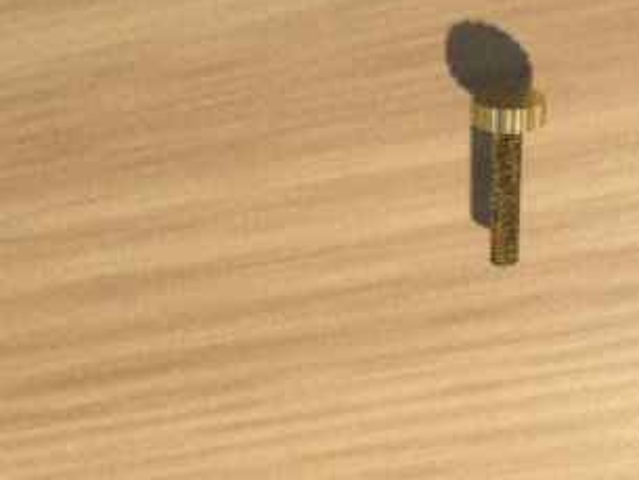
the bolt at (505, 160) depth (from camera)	336 mm
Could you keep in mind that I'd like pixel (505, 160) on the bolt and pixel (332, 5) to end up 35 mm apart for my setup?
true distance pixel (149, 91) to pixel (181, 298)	78 mm
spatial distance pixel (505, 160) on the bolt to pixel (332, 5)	73 mm
